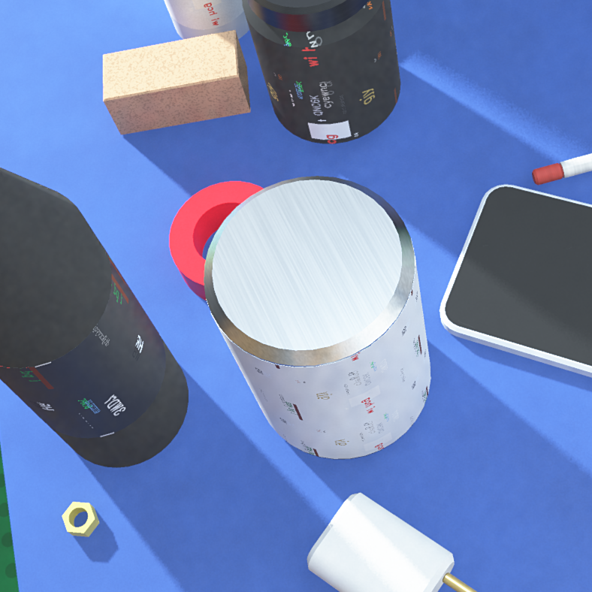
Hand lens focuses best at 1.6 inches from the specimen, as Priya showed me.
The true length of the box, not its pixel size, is 2.7 inches.
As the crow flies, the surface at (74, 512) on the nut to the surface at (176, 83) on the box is 8 inches.
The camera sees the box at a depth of 21.4 inches.
